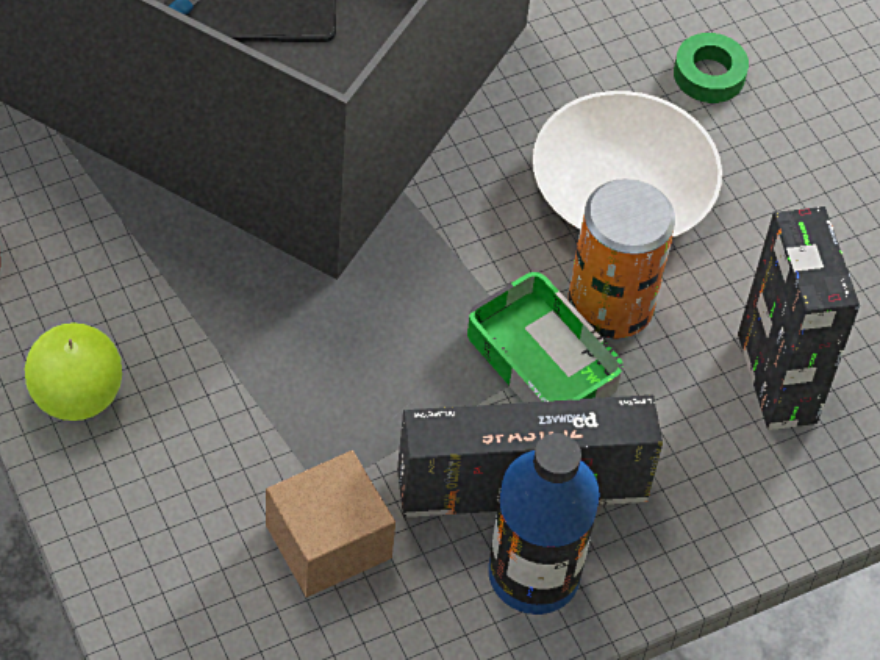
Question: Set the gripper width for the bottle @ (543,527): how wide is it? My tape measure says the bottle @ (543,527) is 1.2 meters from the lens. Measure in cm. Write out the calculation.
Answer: Depth ~ 120.0 cm (from the question)
Opposite edges: (498, 515), (591, 532)
Apparent span = sqrt((591 - 498)**2 + (532 - 515)**2) = 95 px
Focal length ~ 2450 px
Real span = depth * apparent span / focal length = 120.0 * 95 / 2450 = 4.7 cm
